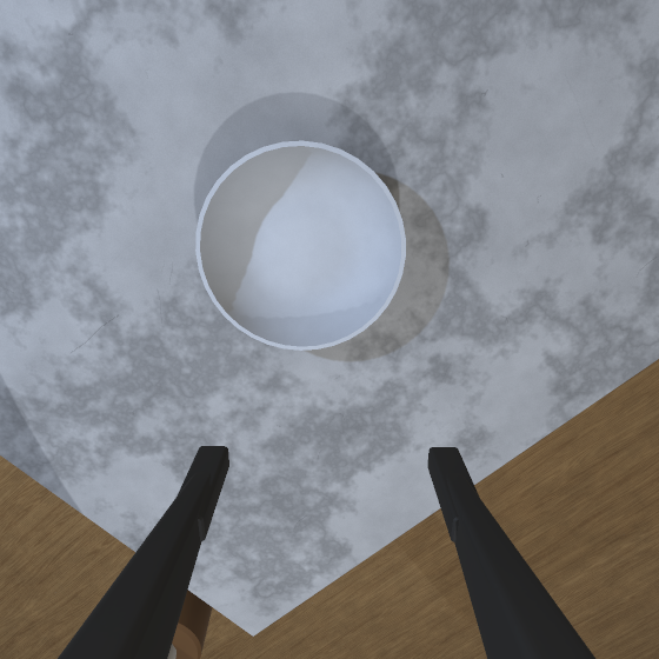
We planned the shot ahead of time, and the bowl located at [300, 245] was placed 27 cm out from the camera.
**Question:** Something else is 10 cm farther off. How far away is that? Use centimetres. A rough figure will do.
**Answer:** 37

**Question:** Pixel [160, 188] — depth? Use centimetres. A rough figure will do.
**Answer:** 26

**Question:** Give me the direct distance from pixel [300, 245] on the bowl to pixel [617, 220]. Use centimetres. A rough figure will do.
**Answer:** 19

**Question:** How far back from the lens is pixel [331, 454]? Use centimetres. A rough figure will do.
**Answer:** 33

